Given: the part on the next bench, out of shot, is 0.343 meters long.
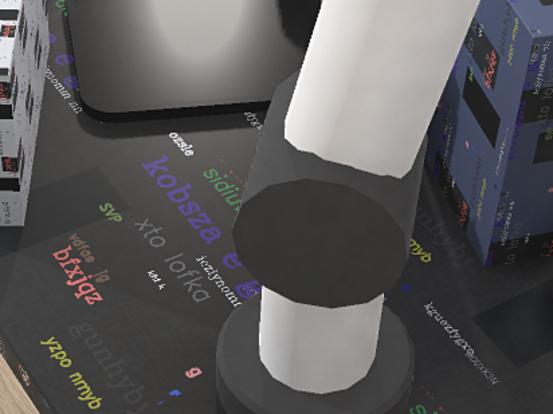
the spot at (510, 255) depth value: 1.074 meters
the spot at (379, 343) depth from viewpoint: 0.968 meters
